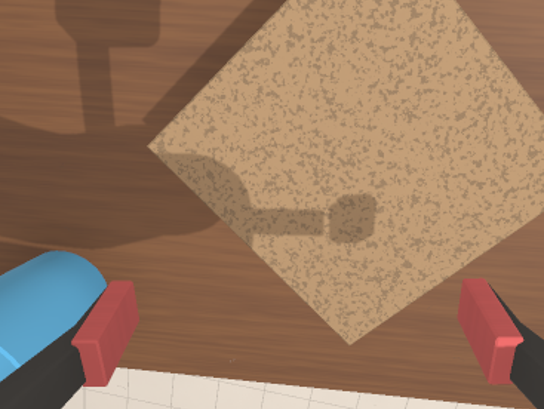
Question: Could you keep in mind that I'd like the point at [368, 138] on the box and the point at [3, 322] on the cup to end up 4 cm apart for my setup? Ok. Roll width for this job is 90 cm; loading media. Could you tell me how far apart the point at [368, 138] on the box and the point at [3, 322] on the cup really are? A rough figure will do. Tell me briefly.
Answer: It comes to 19 cm.

